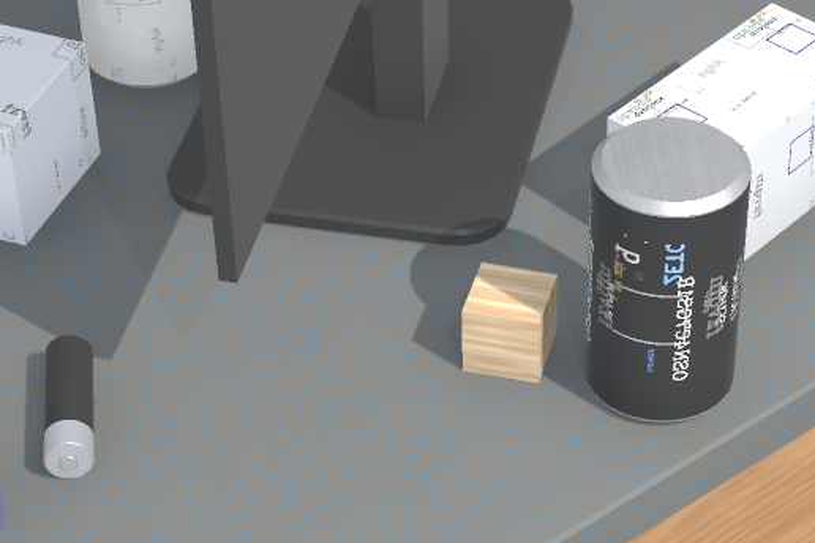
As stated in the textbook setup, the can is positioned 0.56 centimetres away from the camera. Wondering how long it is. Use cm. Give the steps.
0.56 centimetres can't be right, so I'll go by the picture.
Distance from the camera ~ 104.4 cm
Opposite edges: (661, 422), (673, 118)
Apparent span = sqrt((673 - 661)**2 + (422 - 118)**2) = 304 px
Focal length ~ 2450 px
True span = distance from the camera * apparent span / focal length = 104.4 * 304 / 2450 = 13.0 cm
